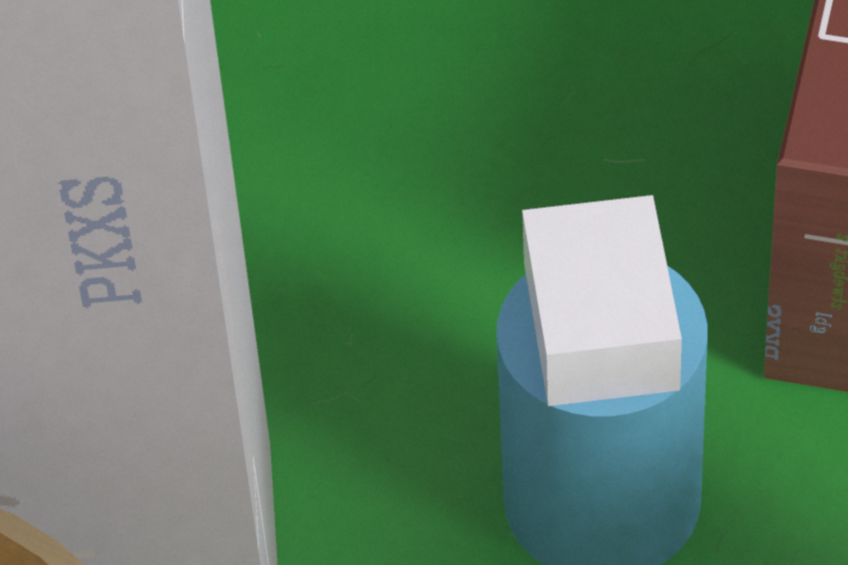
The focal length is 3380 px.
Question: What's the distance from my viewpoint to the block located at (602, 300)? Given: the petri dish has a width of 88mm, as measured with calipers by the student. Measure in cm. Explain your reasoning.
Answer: Real span ≈ 2.9 cm
Edge pixels: (586, 203), (618, 397)
Apparent span = sqrt((618 - 586)^2 + (397 - 203)^2) = 197 px
Distance = focal length * real span / apparent span = 3380 * 2.9 / 197 = 49.8 cm
